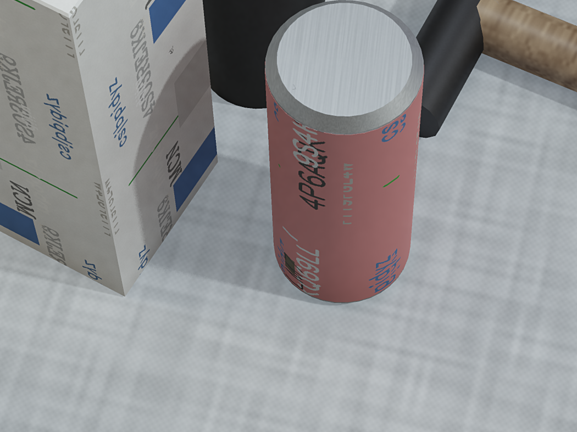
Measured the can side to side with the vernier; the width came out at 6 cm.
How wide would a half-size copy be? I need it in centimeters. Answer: 3
